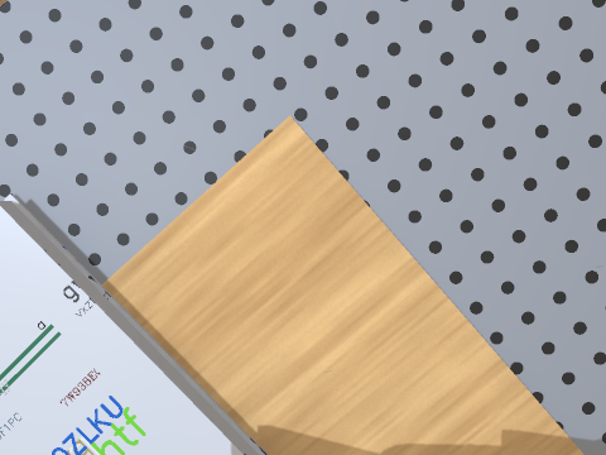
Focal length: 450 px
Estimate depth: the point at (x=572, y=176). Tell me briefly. 143 mm or so.
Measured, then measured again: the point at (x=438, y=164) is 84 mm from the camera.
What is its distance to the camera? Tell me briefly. The stated value is 84 mm.
